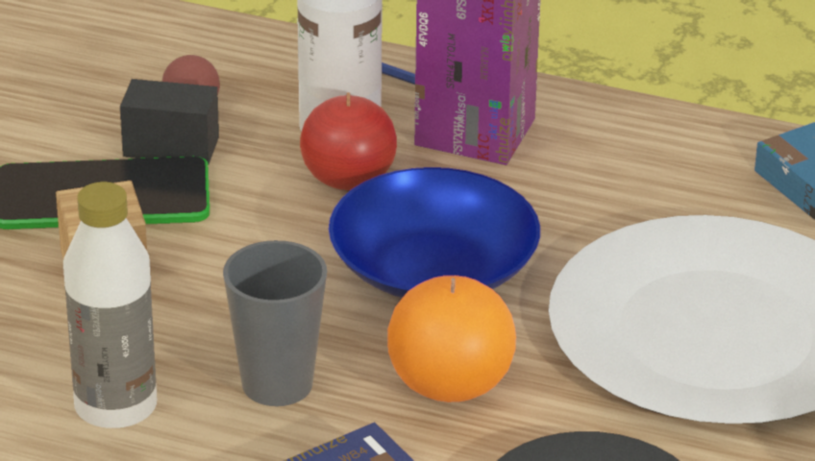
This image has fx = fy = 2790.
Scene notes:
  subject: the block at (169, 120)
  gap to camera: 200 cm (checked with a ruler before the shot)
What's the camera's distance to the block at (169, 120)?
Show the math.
Distance ≈ 200.0 cm (given)
No estimate is needed, so the answer is 200.0 cm.
